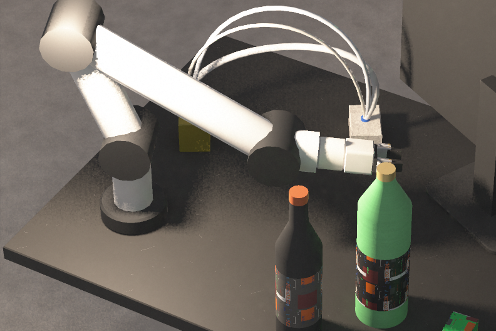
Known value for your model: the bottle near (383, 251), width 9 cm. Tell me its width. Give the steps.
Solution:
Physical span ≈ 9.0 cm (given)
Answer: 9.0 cm
